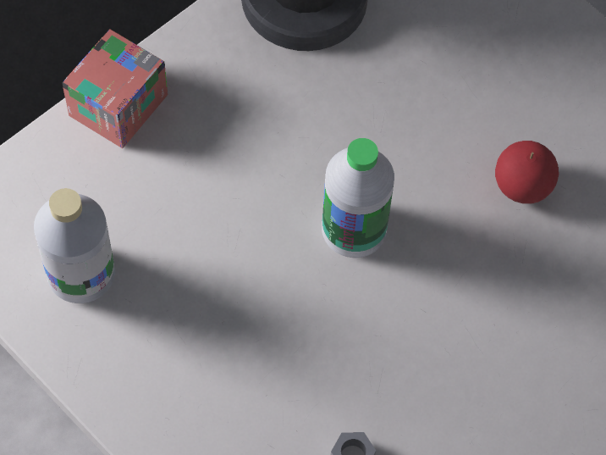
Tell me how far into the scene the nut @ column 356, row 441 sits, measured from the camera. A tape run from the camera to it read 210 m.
It looks closer to 1.65 m, so I'd double-check that 210 m.
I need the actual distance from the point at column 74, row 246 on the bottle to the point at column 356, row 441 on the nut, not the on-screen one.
~0.33 m
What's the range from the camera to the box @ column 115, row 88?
~1.76 m
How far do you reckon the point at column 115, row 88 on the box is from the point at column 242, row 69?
~0.16 m
